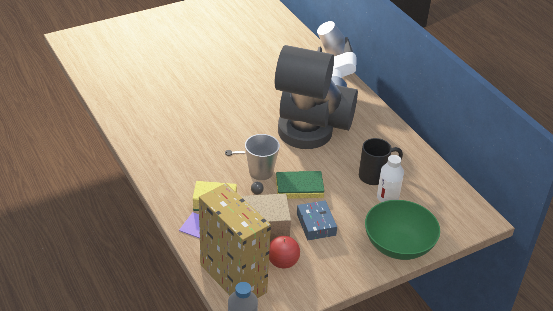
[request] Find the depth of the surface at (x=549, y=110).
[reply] 3.26 m
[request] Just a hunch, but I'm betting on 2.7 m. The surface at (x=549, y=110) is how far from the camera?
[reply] 3.26 m
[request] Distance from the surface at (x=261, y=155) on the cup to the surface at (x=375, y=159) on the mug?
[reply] 0.28 m
